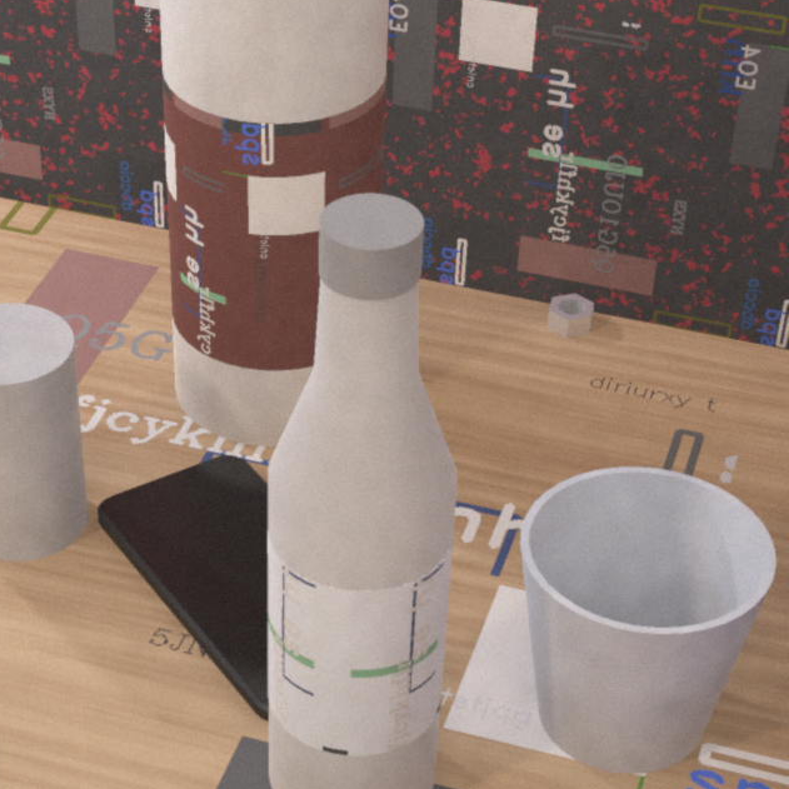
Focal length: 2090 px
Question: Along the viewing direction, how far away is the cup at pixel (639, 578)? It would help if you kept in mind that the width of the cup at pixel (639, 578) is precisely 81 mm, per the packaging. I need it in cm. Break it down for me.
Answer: Physical size ≈ 8.1 cm (as stated)
Endpoints: (523, 567), (734, 663)
Apparent size = √((734 − 523)² + (663 − 567)²) = 232 px
Depth = focal length × physical size ÷ apparent size = 2090 × 8.1 ÷ 232 = 73.0 cm
